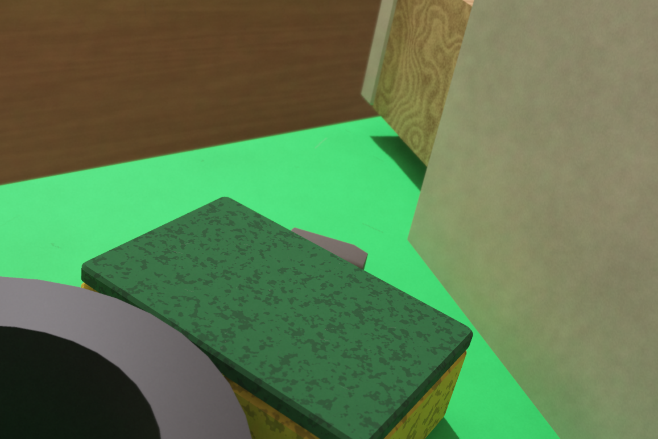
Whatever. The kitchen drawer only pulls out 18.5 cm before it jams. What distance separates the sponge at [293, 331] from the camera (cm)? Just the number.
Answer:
21.6
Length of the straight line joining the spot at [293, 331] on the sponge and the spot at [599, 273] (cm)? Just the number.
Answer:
9
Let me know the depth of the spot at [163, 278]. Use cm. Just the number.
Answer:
22.6
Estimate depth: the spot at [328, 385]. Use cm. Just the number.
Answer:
20.1
